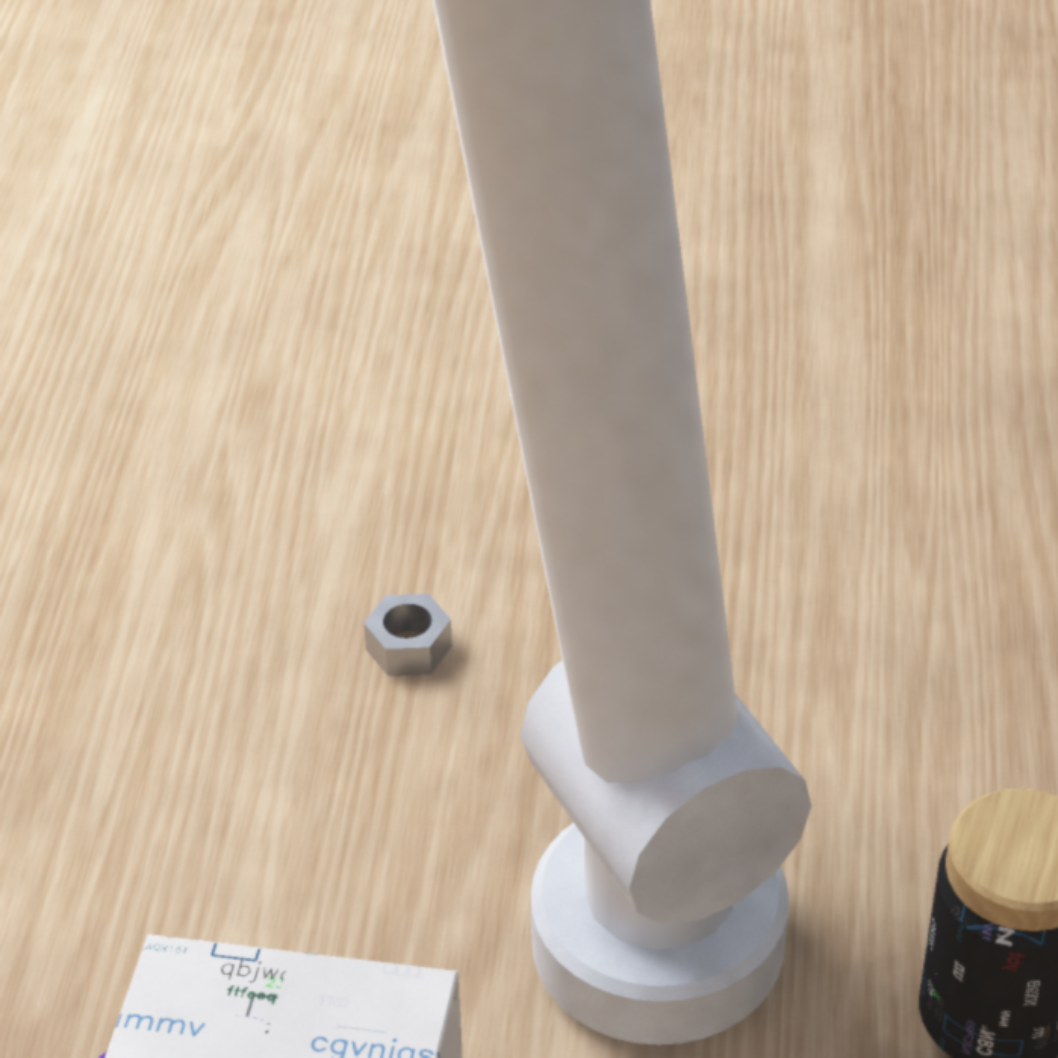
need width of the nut 3.6 cm
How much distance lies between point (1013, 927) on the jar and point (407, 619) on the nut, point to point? 33.4 cm
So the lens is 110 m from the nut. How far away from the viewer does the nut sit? About 113.4 cm, going by the photo. Is 110 m a typo?
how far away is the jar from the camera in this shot 92.1 cm
